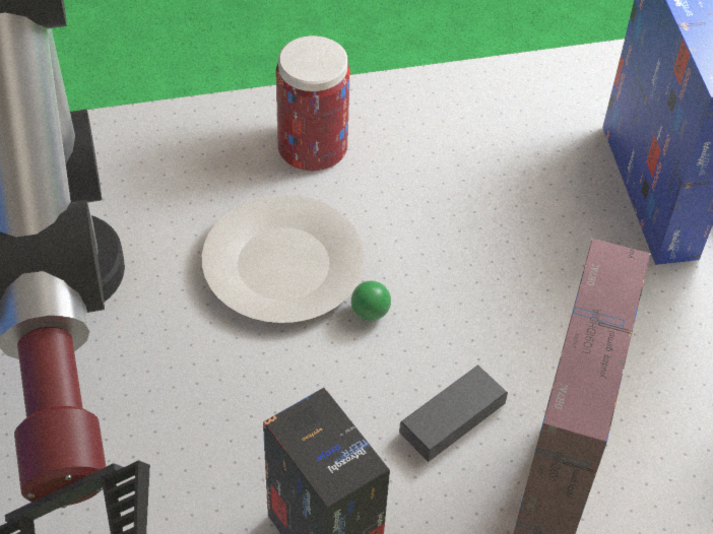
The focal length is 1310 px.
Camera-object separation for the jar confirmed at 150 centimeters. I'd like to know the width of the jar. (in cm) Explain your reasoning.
Depth = 150.0 cm (from the question)
Opposite edges: (276, 103), (348, 103)
Apparent span = 348 - 276 = 72 px
Real span = depth * apparent span / focal length = 150.0 * 72 / 1310 = 8.2 cm
